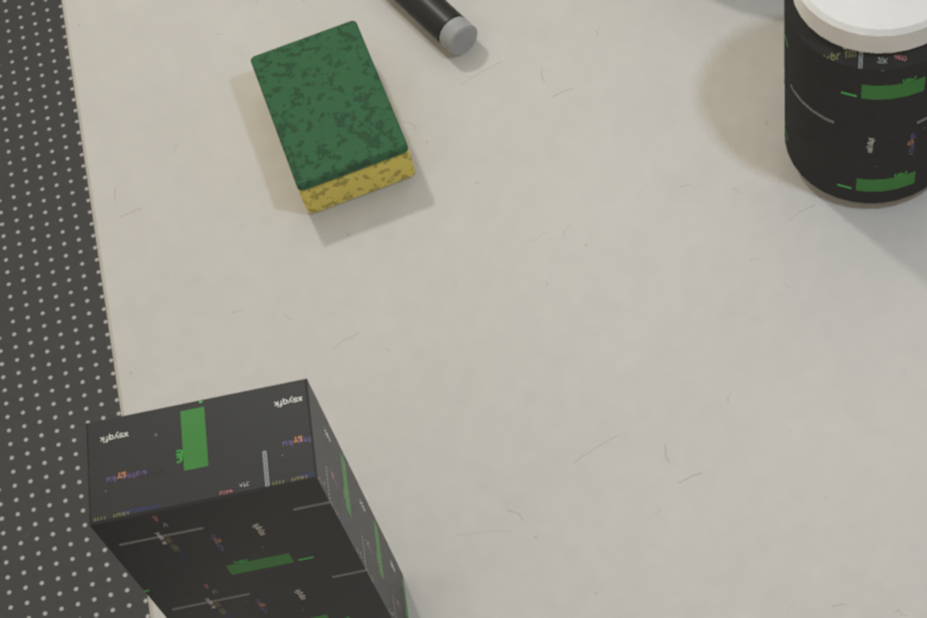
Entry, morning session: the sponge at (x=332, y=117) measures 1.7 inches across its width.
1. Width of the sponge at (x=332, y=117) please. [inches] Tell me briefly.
1.7 inches
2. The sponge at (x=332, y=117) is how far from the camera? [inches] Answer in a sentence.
That's 26.1 inches.
